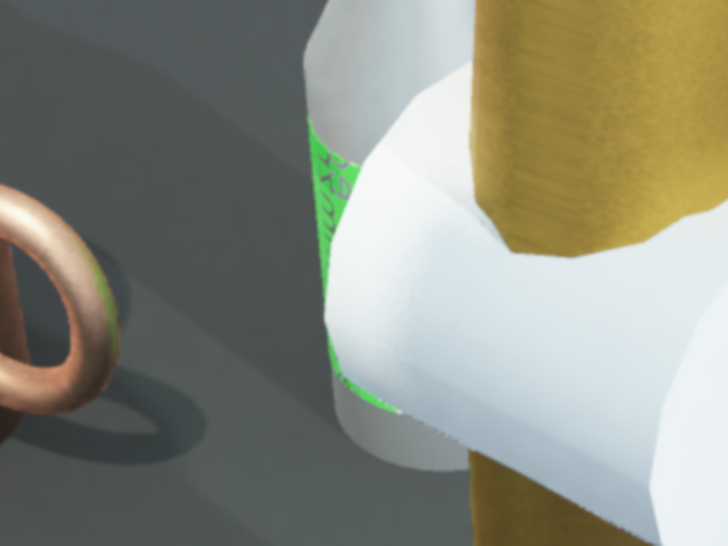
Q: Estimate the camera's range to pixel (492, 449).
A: 453 millimetres.
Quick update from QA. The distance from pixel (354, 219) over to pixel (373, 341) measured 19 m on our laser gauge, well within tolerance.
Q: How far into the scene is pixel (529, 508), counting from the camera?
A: 462 millimetres.
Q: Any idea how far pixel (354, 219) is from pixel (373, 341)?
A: That 19 m doesn't fit this picture. I'd estimate 19 millimetres.
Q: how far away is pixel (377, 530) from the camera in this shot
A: 639 millimetres.
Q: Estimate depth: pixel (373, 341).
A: 456 millimetres.
